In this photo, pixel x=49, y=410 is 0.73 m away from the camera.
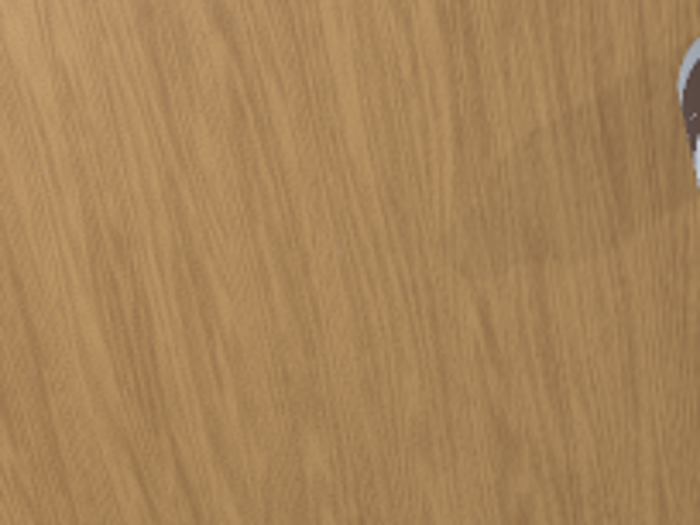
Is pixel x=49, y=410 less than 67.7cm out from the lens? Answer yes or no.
No
